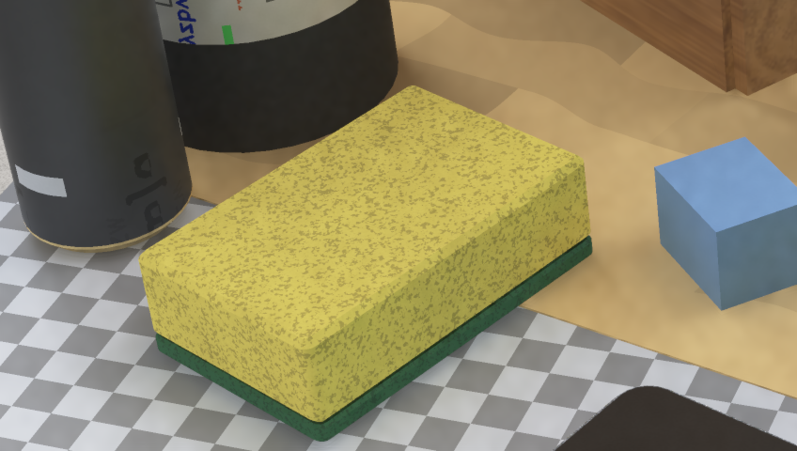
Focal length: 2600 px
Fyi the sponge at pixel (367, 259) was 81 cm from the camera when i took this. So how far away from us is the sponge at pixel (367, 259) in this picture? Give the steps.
Distance: about 81.0 cm (your figure)
No estimate is needed, so the answer is 81.0 cm.
